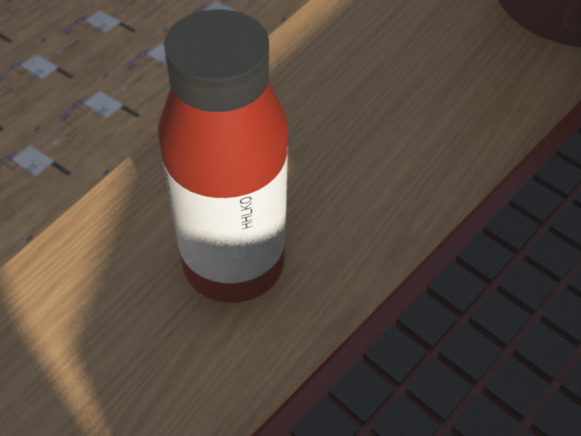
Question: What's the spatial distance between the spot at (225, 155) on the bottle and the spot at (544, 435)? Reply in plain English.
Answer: 140 millimetres or so.

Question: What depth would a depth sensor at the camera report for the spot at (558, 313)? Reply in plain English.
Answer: Somewhere near 263 millimetres.

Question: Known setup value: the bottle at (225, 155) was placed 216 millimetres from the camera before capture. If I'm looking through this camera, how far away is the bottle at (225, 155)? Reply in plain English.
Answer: The depth is 216 millimetres.

